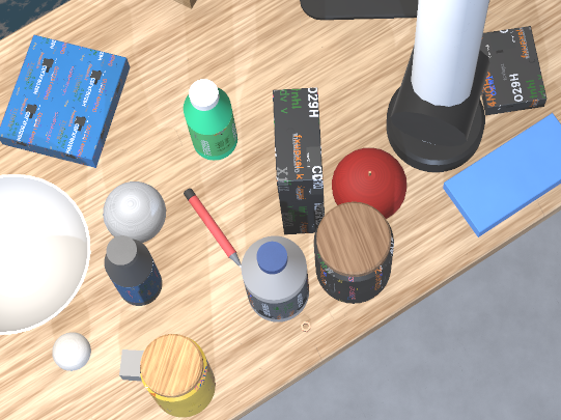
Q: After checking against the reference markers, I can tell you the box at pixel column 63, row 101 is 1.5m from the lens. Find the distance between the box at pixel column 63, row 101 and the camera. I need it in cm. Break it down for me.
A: Depth ≈ 150.0 cm (as stated)
So the depth is 150.0 cm.
